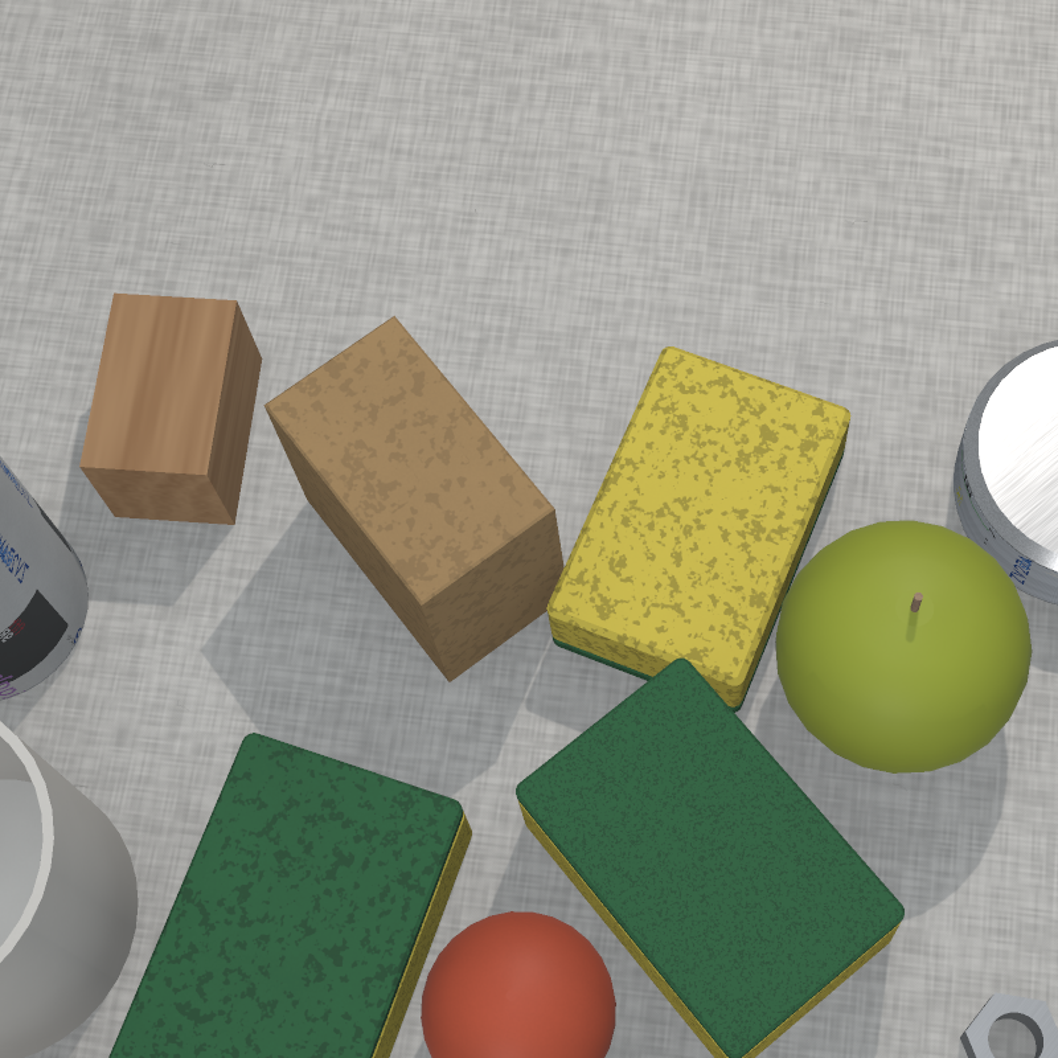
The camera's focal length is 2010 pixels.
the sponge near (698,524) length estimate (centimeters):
10.5
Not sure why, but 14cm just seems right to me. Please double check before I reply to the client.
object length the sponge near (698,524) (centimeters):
10.5
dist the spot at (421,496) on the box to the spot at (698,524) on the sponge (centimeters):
9.4
